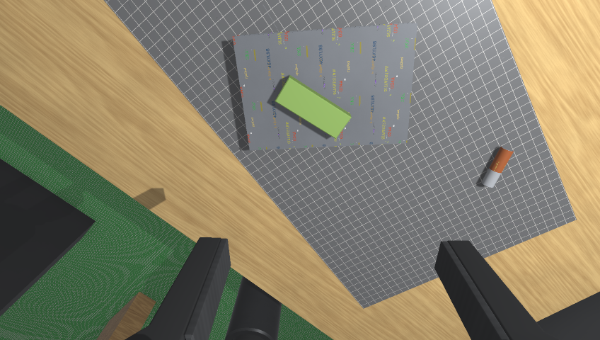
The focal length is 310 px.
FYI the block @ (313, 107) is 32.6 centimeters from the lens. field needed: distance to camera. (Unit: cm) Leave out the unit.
32.6

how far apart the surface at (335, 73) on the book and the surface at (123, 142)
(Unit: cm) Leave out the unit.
27.8

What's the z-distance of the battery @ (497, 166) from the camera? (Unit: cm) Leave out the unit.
37.4

